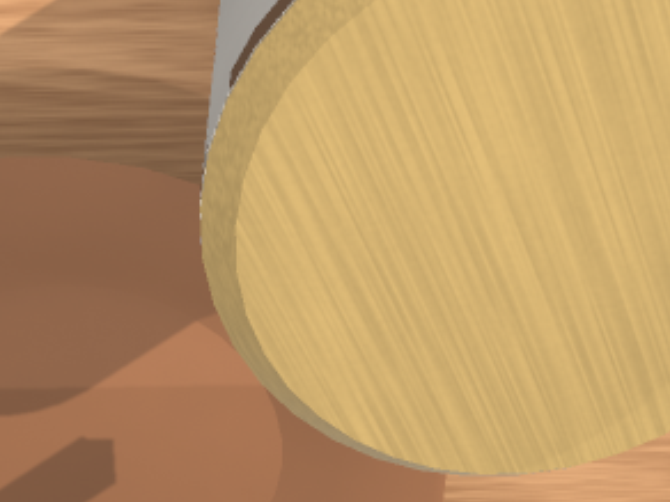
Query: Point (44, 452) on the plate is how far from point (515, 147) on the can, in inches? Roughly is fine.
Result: 7 inches
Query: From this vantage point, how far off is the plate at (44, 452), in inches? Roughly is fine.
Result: 10 inches
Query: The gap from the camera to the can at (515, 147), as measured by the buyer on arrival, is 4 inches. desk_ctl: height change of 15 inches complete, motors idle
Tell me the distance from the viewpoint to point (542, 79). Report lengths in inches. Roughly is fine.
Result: 4 inches
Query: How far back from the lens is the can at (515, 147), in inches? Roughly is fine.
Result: 4 inches
